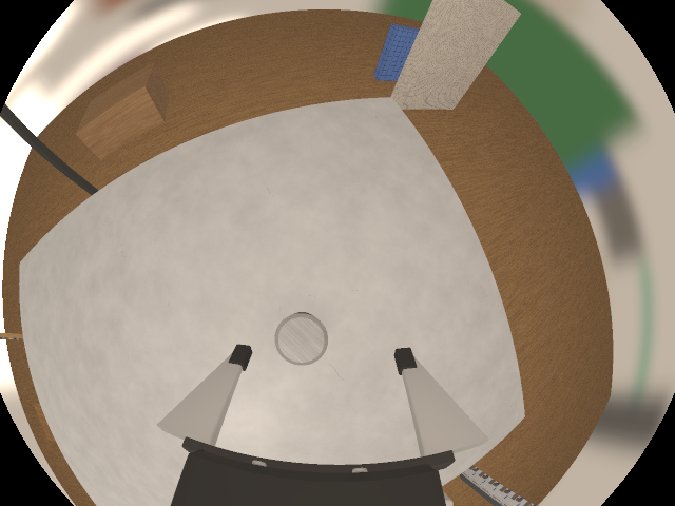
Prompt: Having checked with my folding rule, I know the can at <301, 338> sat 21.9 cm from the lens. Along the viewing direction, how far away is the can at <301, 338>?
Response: 21.9 cm.

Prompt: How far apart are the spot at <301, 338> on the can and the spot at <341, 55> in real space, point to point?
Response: Approximately 299.6 cm.

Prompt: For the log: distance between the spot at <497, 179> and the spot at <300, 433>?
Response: Approximately 246.3 cm.

